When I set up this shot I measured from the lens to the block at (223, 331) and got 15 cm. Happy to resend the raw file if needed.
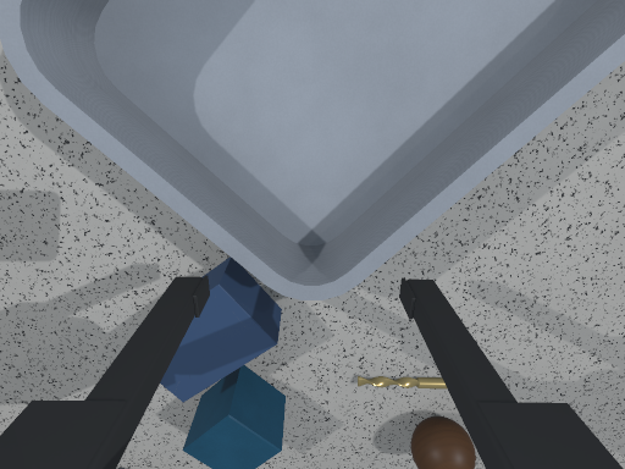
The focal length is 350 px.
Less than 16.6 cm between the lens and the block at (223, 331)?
Yes.
